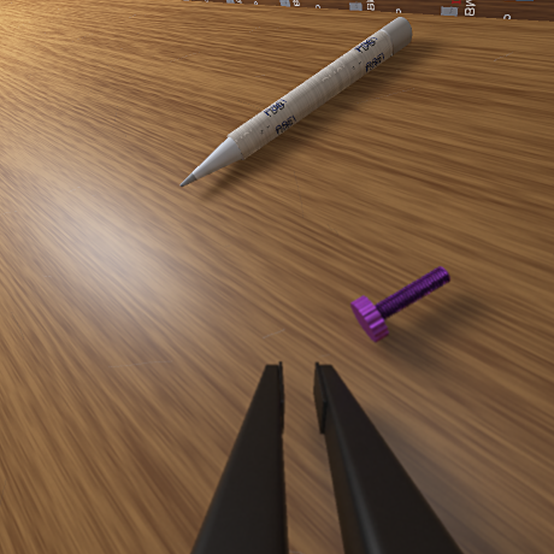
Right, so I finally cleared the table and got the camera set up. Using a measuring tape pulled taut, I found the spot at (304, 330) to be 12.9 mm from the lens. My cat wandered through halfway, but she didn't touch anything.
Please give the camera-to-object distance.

I think there's been a mix-up: it looks like 12.9 centimetres, not 12.9 mm.

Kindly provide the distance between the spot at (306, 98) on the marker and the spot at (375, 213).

7.5 centimetres

